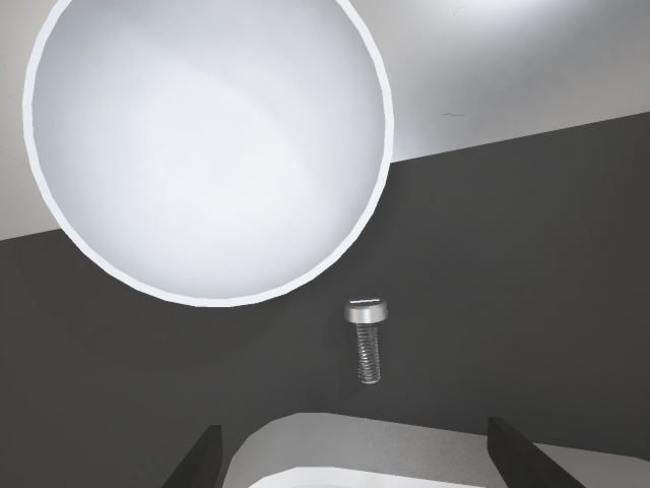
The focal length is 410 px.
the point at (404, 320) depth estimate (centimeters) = 19.1
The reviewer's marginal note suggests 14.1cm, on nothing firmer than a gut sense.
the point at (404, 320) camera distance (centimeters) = 19.1
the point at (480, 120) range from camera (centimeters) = 18.3
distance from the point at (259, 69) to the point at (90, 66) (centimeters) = 6.3
